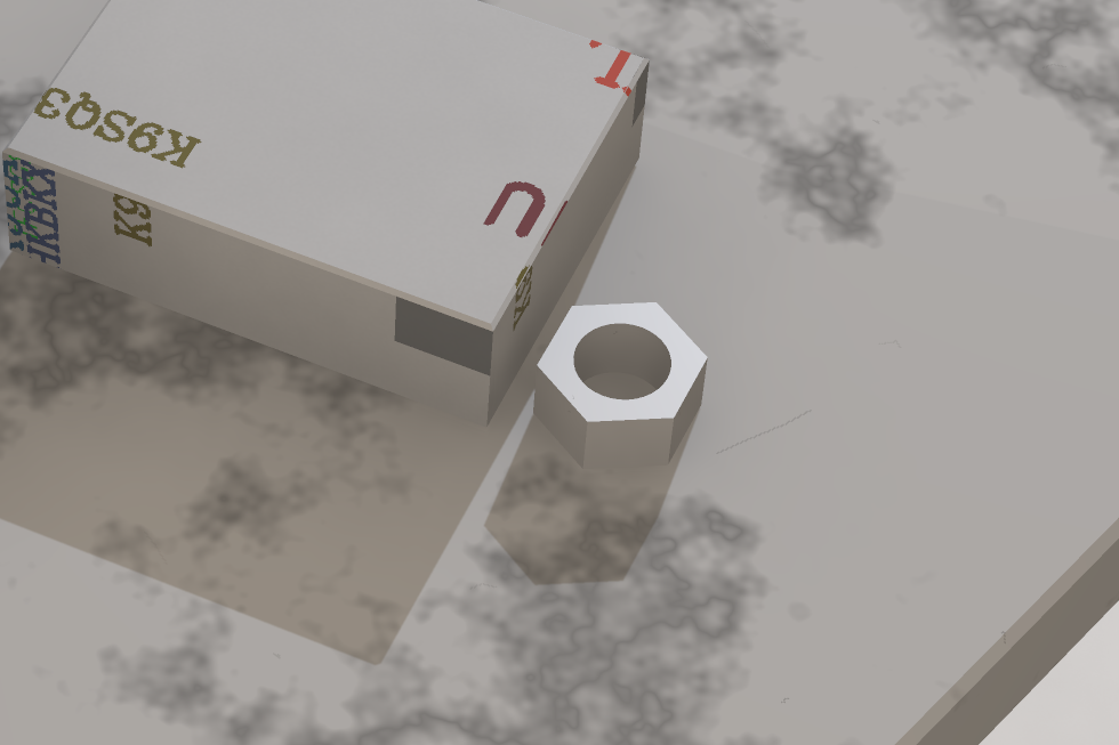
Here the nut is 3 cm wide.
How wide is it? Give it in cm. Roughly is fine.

3 cm wide.

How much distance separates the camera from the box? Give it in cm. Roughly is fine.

Depth: 73 cm.

